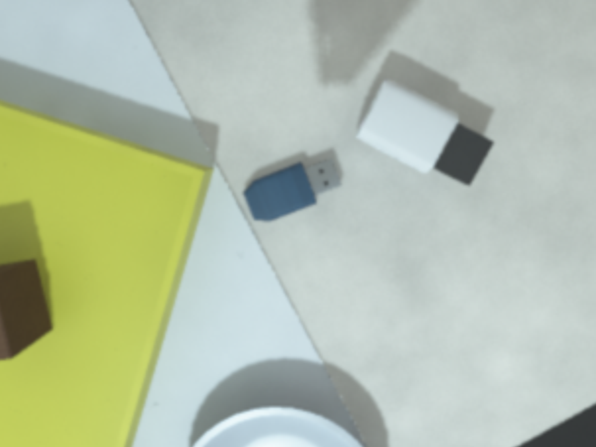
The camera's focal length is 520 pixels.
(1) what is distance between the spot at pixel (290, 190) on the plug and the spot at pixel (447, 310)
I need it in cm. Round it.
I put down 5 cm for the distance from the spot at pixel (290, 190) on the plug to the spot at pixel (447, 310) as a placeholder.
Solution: 9 cm
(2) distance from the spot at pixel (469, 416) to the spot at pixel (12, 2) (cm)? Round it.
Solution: 26 cm
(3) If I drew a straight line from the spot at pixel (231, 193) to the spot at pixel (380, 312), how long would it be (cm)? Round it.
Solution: 8 cm
